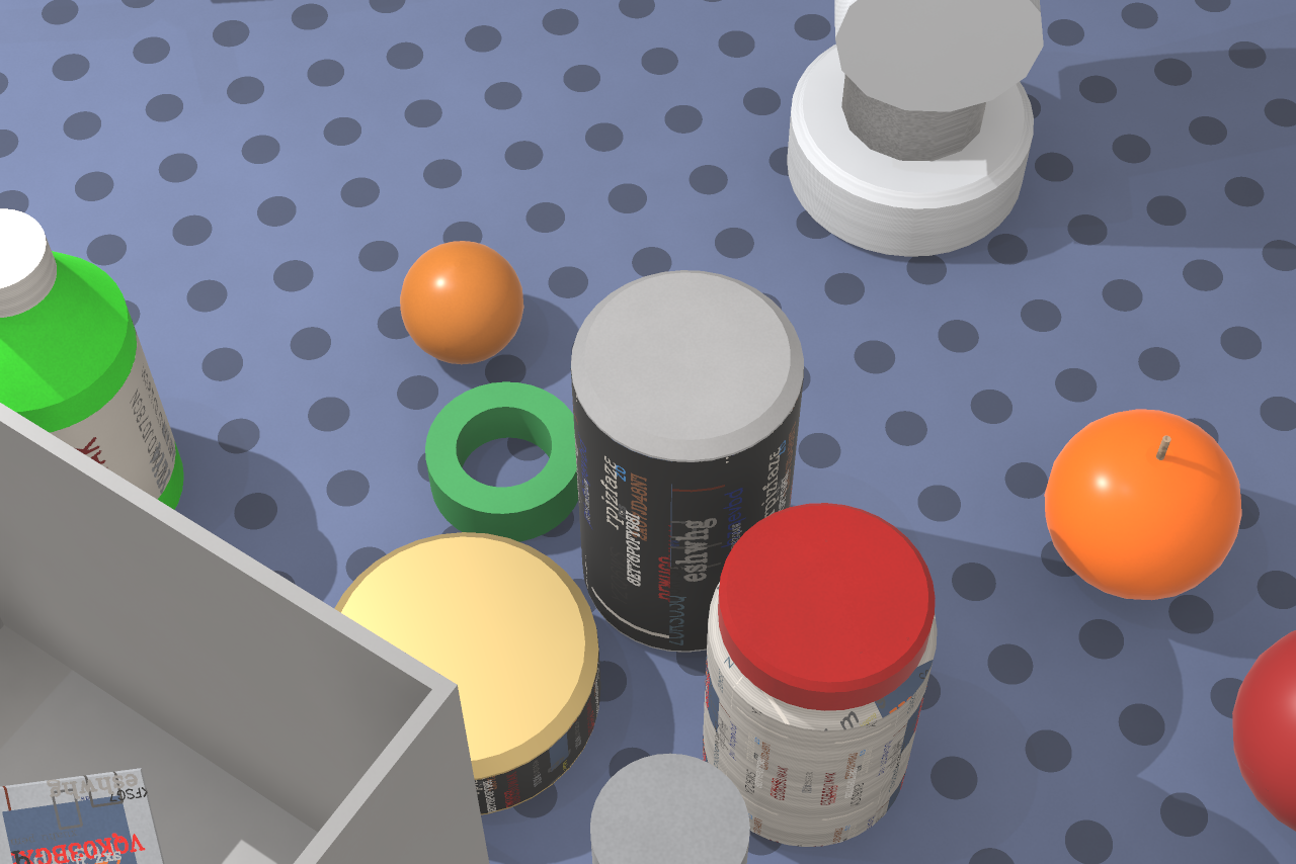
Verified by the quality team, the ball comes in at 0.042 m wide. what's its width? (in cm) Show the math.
Actual span ≈ 4.2 cm (as stated)
No estimate is needed, so the answer is 4.2 cm.
